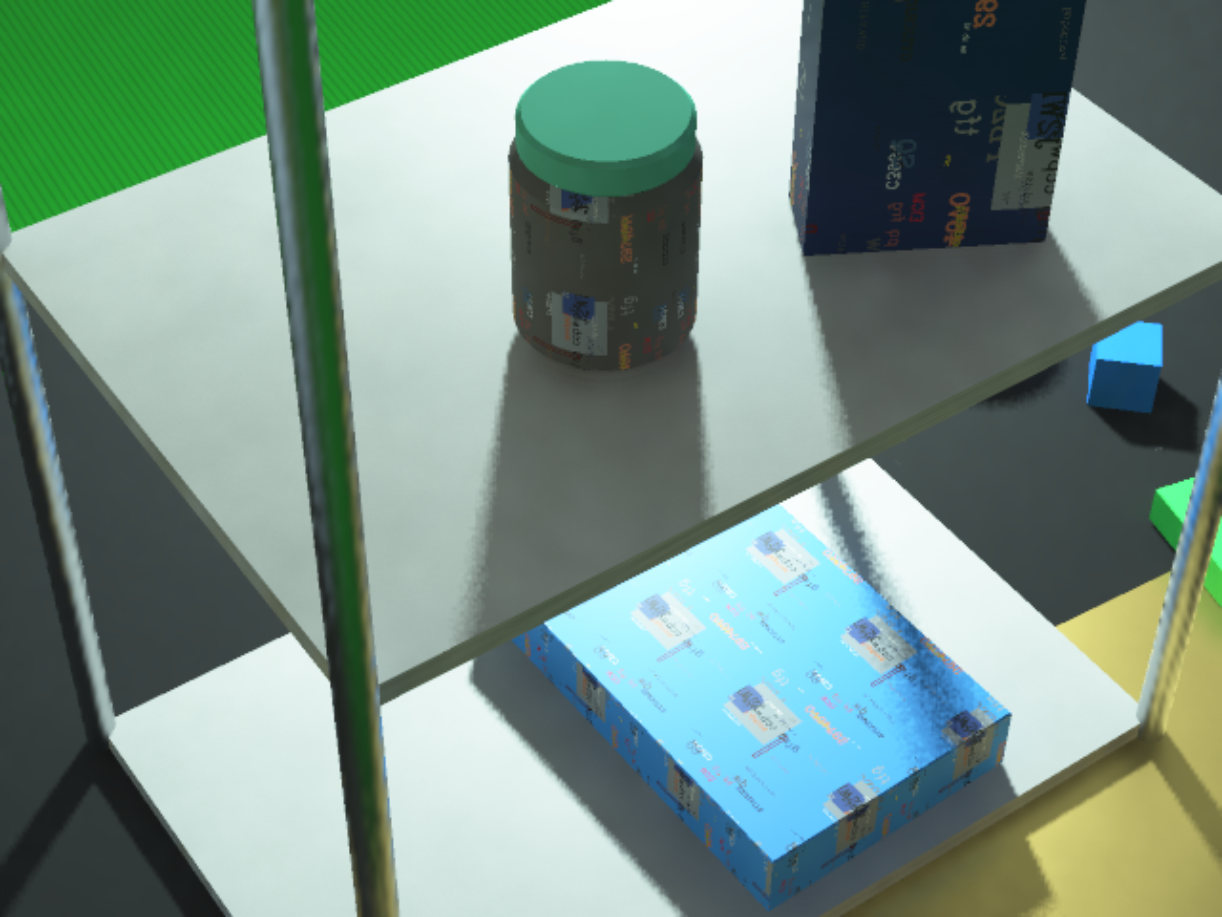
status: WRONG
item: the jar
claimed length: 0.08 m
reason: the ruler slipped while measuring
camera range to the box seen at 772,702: 1.094 m.
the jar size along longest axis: 0.11 m.
